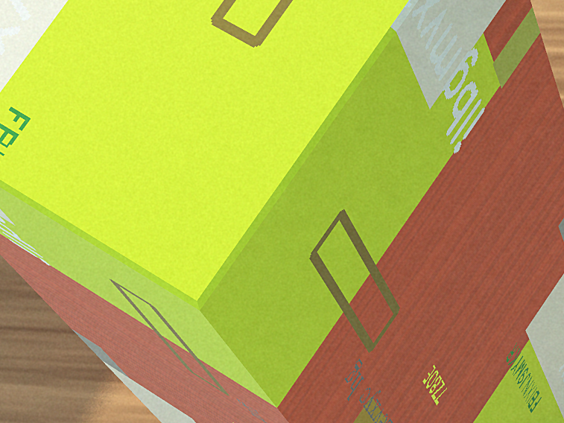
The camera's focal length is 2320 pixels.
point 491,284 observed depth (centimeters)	40.3
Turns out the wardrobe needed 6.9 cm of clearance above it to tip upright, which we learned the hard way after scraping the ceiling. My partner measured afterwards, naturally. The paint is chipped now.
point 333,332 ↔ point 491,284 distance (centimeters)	5.7
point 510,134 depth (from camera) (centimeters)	37.5
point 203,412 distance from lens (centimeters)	41.8
